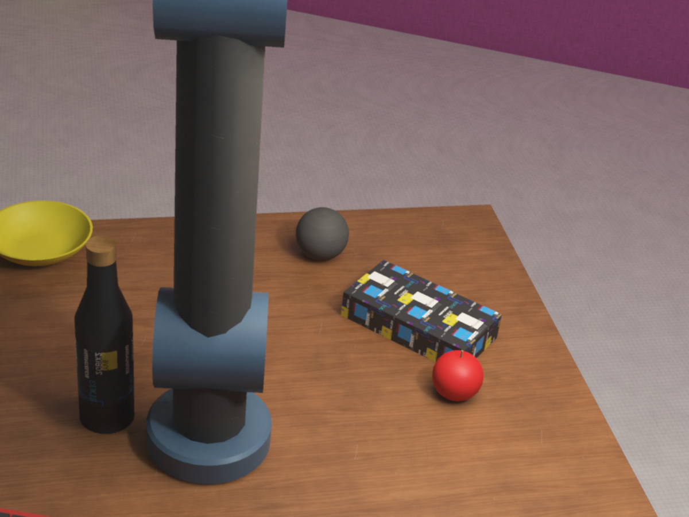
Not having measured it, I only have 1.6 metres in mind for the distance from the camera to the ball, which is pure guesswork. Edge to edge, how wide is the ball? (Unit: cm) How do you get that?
Depth ~ 160.2 cm
Edges: (295, 234), (348, 234)
Apparent span = 348 - 295 = 53 px
Focal length ~ 1220 px
Actual span = depth * apparent span / focal length = 160.2 * 53 / 1220 = 7.0 cm
